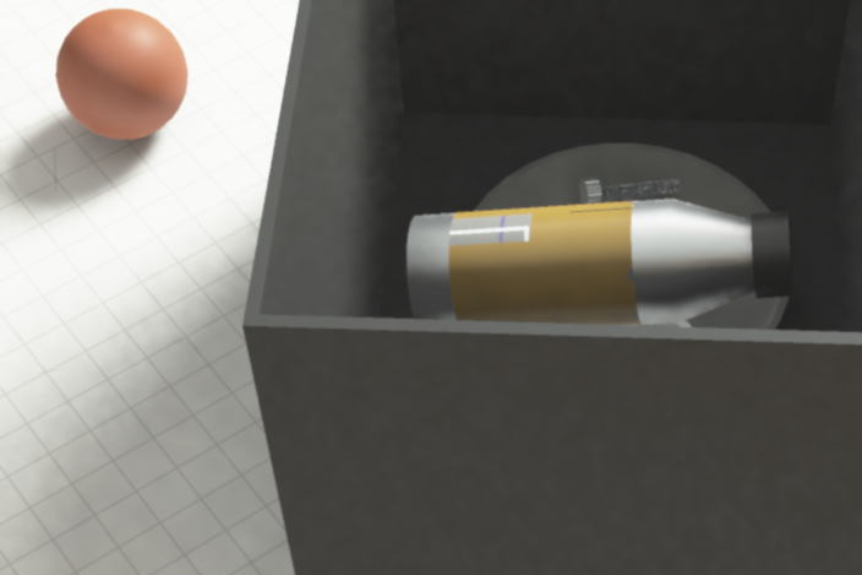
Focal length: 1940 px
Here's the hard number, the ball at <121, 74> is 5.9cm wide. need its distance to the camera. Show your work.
Real size ~ 5.9 cm, as given
Edges: (74, 26), (168, 120)
Size in the image = sqrt((168 - 74)**2 + (120 - 26)**2) = 133 px
Depth = focal length * real size / size in the image = 1940 * 5.9 / 133 = 86.1 cm
